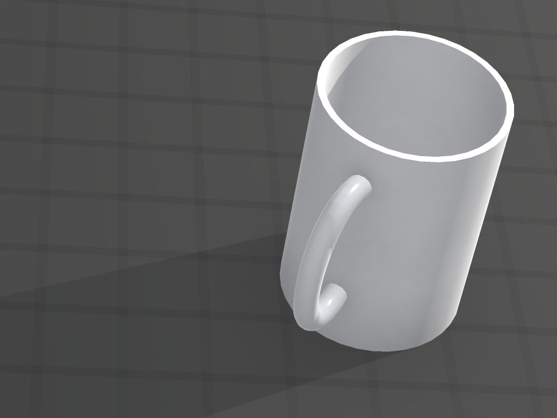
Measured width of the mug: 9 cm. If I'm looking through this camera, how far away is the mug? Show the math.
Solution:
Physical size ≈ 9.0 cm, as given
Endpoints: (300, 164), (484, 218)
Apparent size = √((484 - 300)² + (218 - 164)²) = 192 px
Focal length ≈ 1890 px
Depth = focal length · physical size / apparent size = 1890 · 9.0 / 192 = 88.6 cm
